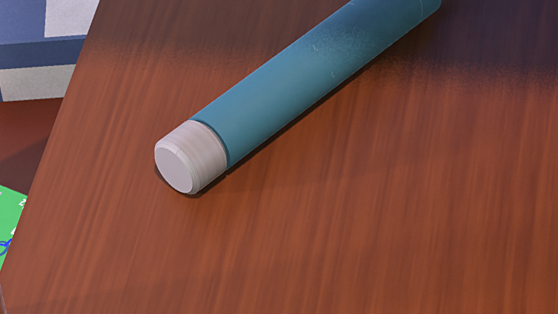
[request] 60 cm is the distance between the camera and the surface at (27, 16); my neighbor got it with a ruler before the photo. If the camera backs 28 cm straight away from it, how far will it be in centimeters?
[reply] Going by the figure you gave, it's 88 cm.
